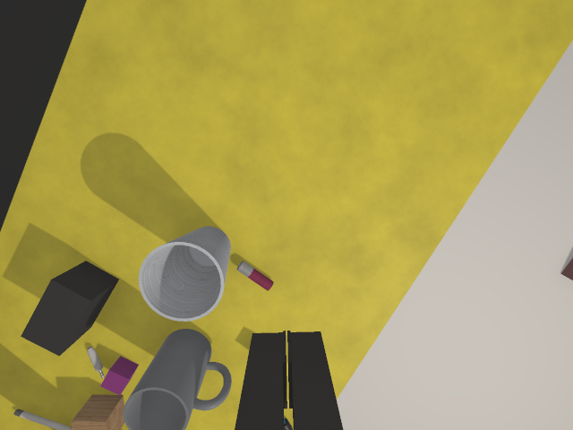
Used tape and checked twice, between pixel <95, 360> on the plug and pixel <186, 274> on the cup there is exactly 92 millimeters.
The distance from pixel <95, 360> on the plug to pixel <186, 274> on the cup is 92 millimeters.
